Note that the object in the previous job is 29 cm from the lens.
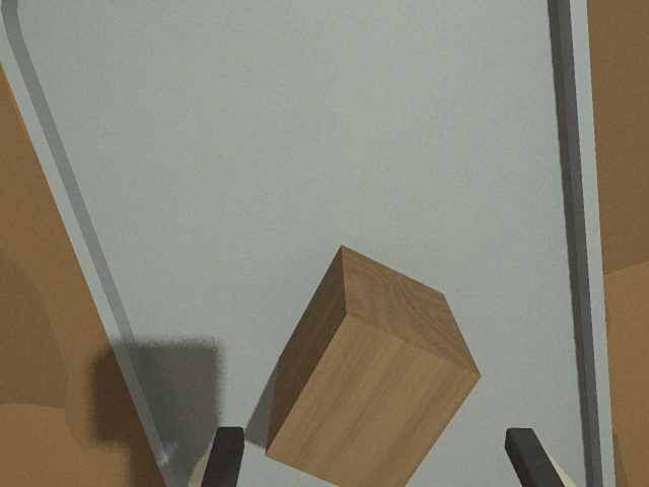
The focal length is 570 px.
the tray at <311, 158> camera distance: 21.4 cm
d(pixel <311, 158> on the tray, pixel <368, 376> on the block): 8.4 cm
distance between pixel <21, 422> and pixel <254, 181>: 15.6 cm
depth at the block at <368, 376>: 17.6 cm
